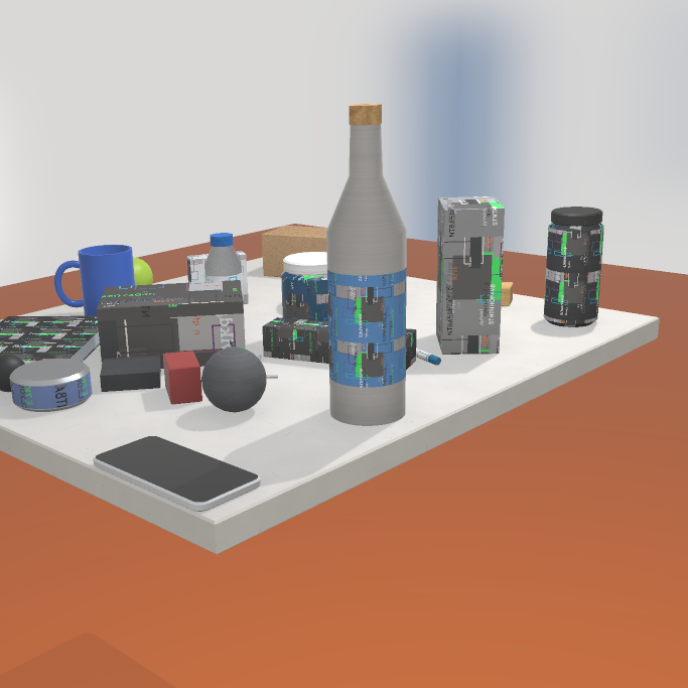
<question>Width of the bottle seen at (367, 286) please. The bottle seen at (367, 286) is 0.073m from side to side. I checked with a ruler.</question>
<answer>0.073m.</answer>
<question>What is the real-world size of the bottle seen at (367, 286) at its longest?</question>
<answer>About 0.303m.</answer>
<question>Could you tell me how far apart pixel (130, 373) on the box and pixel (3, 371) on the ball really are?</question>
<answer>About 0.139m.</answer>
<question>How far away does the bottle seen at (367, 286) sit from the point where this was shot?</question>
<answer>About 0.934m.</answer>
